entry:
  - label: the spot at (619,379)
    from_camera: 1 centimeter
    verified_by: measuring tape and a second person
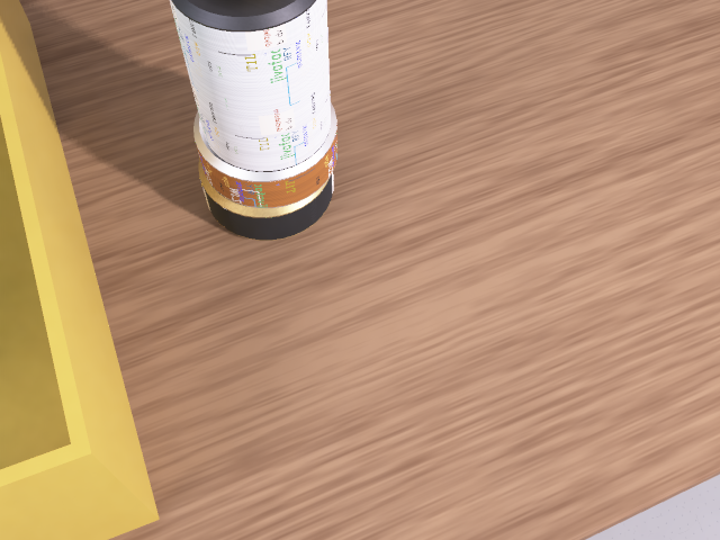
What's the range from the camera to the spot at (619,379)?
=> It looks closer to 44 centimeters, so I'd double-check that 1 centimeter.
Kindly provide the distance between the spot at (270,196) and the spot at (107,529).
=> Estimated: 20 centimeters.
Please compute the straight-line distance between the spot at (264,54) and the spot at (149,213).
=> 19 centimeters
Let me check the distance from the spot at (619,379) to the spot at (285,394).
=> Roughly 19 centimeters.
